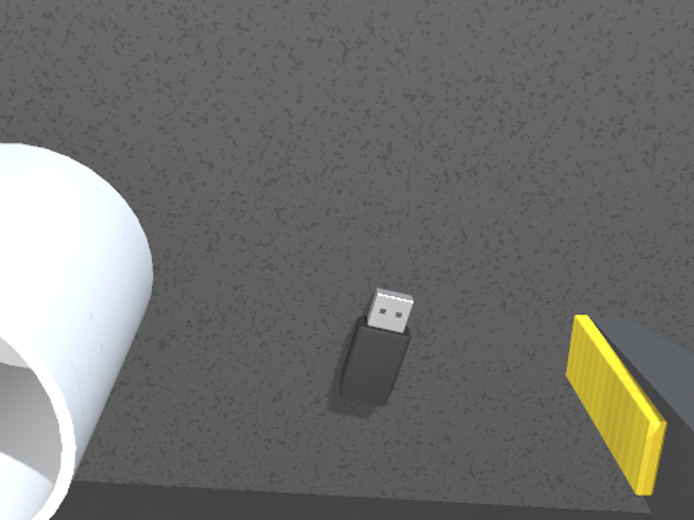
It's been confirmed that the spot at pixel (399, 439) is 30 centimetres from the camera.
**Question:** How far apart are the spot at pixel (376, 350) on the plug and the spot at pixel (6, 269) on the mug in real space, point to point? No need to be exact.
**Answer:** around 13 centimetres

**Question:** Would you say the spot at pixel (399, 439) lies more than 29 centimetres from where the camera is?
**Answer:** yep

